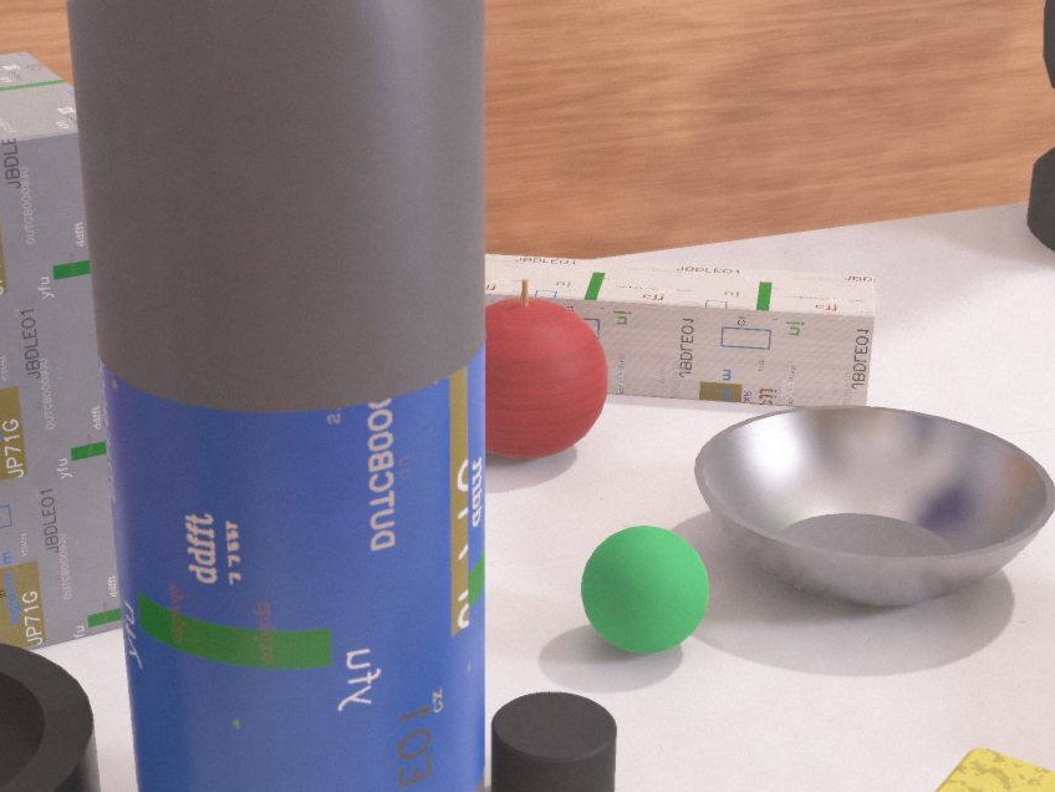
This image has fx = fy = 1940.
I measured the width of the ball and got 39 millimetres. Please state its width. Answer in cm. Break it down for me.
Physical size = 3.9 cm (your figure)
There's nothing to calculate: the width is 3.9 cm.
